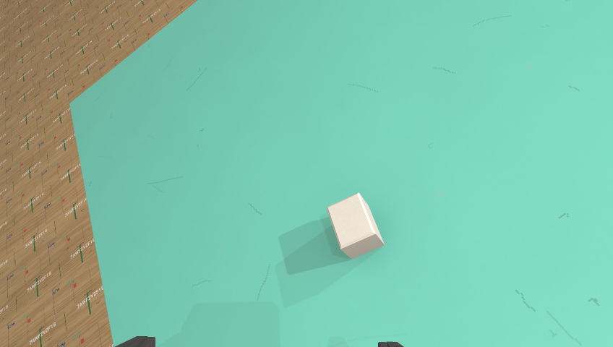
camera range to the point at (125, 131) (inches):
13
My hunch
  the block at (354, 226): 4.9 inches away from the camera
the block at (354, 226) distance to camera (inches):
7.4
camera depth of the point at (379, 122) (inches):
9.2
